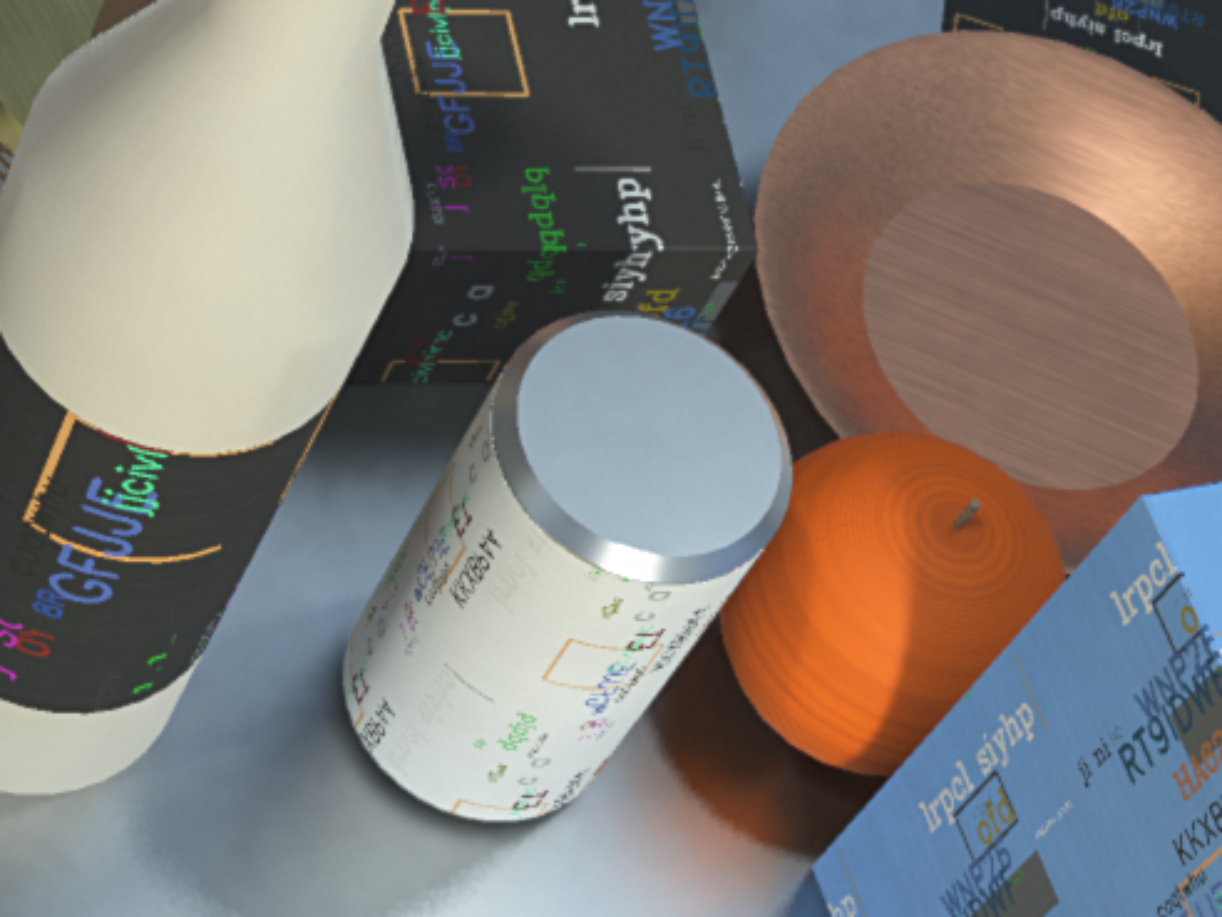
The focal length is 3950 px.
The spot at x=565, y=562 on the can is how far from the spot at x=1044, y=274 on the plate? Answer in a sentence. I'd say 26.9 cm.
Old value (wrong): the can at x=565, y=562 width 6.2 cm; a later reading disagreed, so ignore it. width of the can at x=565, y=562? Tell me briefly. About 6.3 cm.
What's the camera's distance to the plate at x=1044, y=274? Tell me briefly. Roughly 102.5 cm from the viewpoint.
